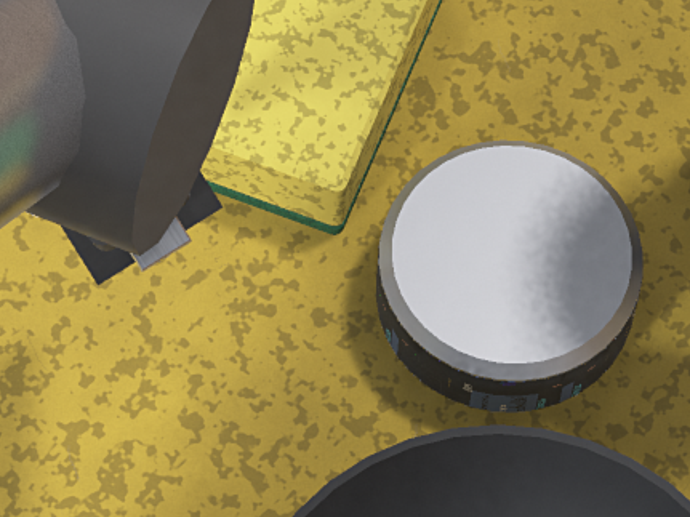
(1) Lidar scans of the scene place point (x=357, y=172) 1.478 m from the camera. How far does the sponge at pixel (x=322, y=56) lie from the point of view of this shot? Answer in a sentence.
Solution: It's 1.481 m away.
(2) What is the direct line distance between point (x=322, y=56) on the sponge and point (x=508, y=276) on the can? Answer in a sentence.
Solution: It comes to 0.124 m.
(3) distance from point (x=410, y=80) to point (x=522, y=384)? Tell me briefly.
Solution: 0.164 m
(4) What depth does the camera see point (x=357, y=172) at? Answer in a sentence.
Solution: It's 1.478 m.
